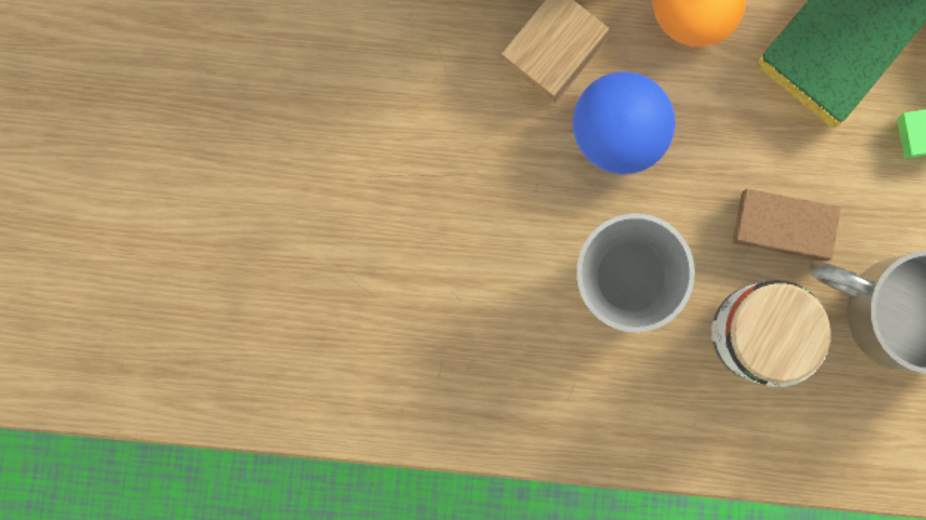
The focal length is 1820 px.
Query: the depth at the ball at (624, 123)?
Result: 114.9 centimeters.
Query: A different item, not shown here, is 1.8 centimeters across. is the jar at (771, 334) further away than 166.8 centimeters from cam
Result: No.
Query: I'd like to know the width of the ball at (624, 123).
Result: 6.4 centimeters.
